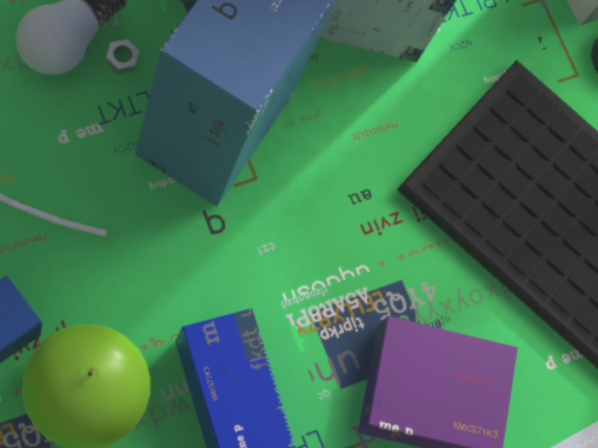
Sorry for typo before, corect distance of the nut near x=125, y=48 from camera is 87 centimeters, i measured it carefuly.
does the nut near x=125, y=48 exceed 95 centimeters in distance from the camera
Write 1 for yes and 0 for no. 0
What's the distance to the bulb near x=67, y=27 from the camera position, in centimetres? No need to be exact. 83
